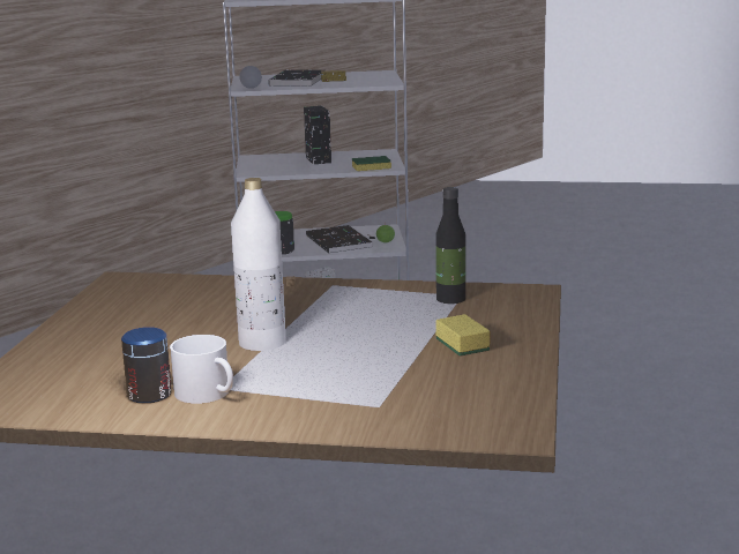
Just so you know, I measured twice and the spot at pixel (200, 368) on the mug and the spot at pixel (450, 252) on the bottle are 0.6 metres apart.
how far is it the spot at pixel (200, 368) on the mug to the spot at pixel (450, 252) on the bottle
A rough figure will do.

0.6 metres

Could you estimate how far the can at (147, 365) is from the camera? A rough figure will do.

1.8 metres from the camera.

